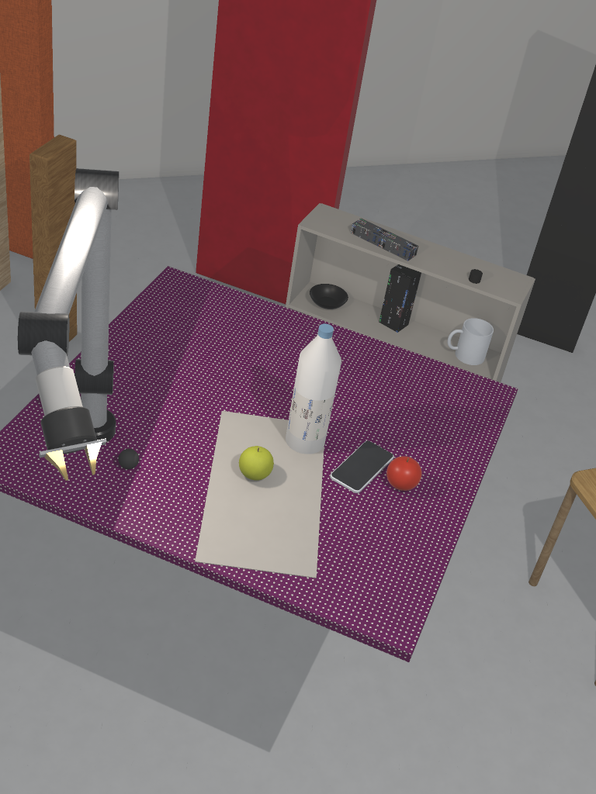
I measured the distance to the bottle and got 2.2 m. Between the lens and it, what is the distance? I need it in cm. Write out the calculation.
Distance from the camera: about 220.0 cm, as given
Answer: 220.0 cm
